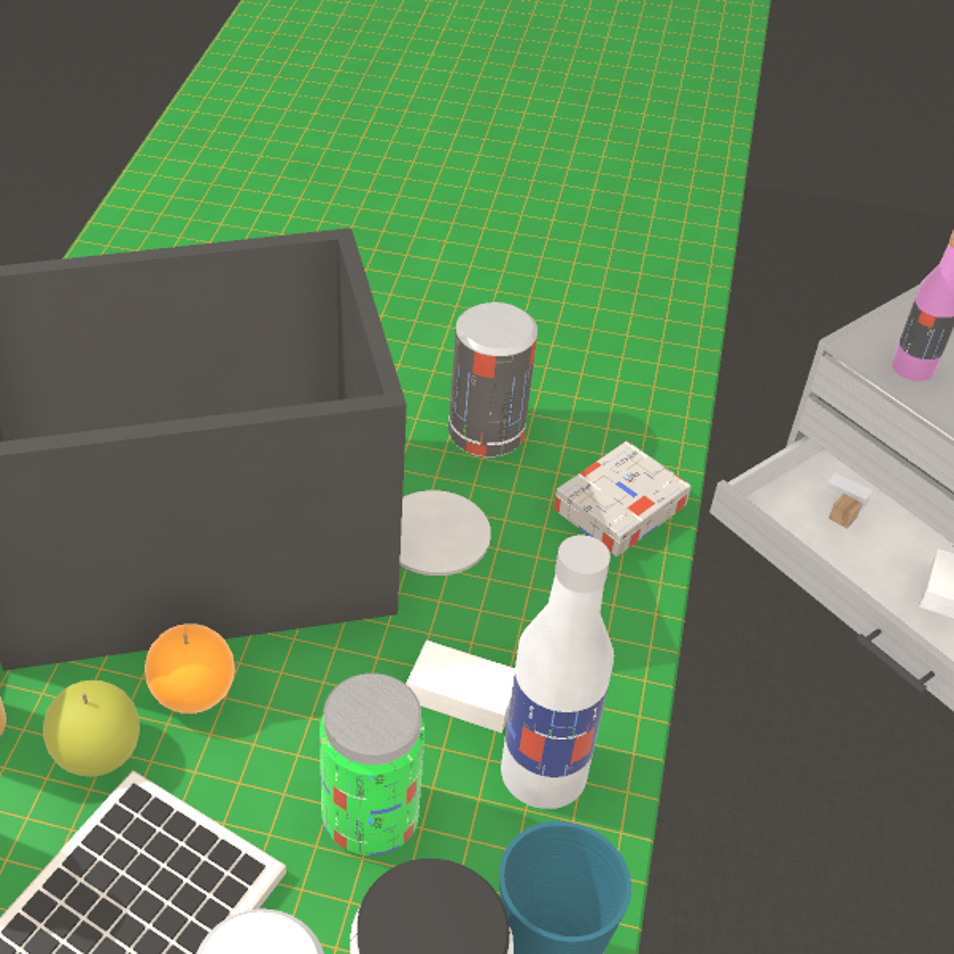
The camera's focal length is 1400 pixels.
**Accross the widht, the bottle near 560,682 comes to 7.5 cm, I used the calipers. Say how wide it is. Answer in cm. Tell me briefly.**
7.5 cm

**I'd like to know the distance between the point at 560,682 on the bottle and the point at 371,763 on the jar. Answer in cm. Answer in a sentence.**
It comes to 16.4 cm.

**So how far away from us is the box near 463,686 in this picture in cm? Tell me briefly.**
130.4 cm.

